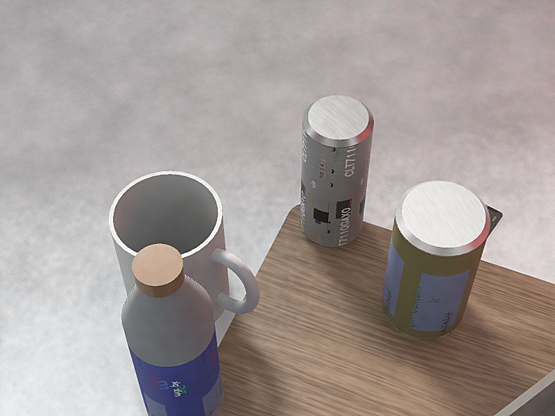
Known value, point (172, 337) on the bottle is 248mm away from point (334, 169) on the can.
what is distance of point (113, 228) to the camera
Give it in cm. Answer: About 81.3 centimeters.
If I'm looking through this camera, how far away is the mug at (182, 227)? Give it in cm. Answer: About 91.9 centimeters.
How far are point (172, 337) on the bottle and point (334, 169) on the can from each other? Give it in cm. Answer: 24.8 centimeters.
